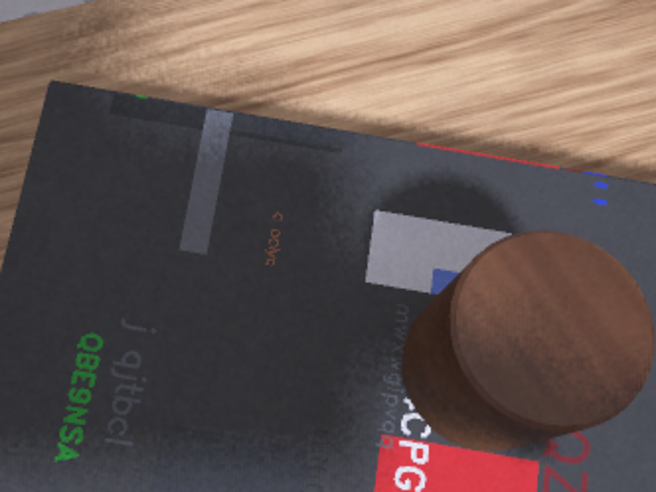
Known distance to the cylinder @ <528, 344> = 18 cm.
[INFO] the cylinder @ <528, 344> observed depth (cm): 18
